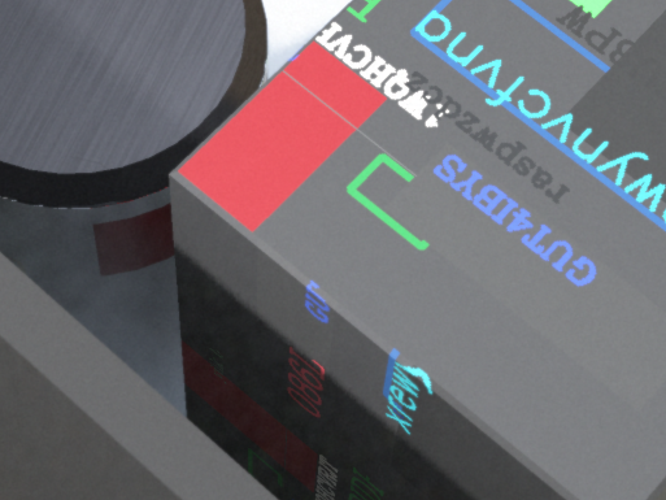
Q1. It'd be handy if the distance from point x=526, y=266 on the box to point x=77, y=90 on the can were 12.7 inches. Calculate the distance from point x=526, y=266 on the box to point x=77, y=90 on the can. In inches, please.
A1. about 4.7 inches

